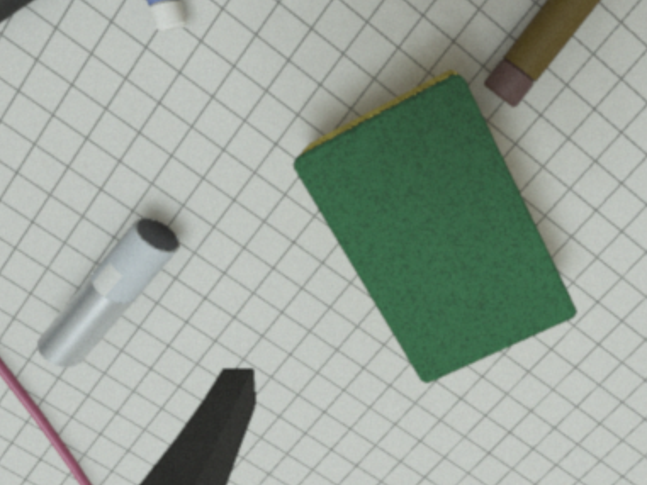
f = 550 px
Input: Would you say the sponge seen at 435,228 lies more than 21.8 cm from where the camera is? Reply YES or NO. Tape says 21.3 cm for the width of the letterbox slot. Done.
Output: NO
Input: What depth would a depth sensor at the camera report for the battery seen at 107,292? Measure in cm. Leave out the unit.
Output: 21.7
